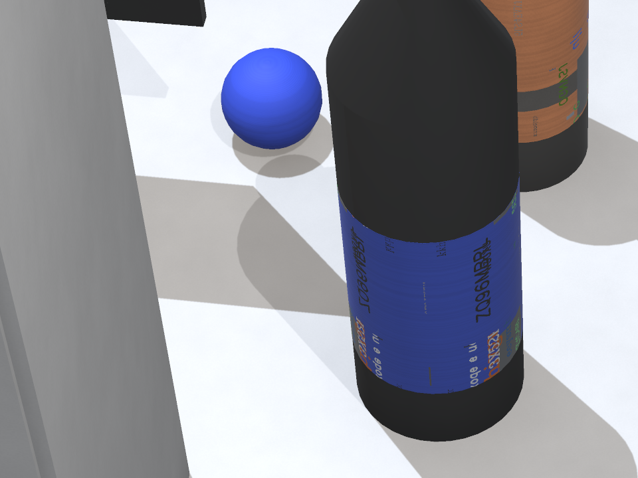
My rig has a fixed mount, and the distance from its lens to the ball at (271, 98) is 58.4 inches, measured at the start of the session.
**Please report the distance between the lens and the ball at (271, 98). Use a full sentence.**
The camera is separated from the ball at (271, 98) by 58.4 inches.

